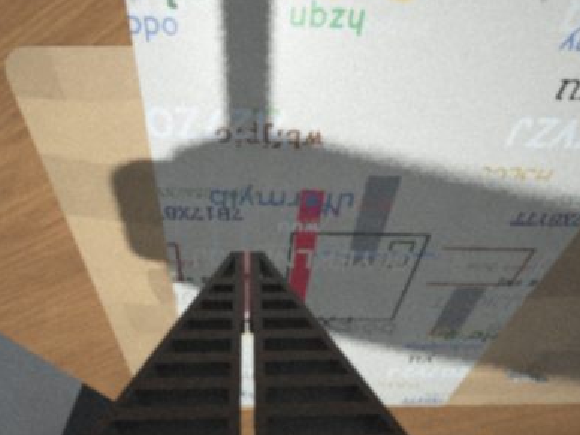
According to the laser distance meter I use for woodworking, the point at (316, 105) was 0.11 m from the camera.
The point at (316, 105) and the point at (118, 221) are 0.09 m apart.
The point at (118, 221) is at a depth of 0.13 m.
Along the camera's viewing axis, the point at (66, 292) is 0.152 m out.
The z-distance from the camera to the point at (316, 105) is 0.11 m.
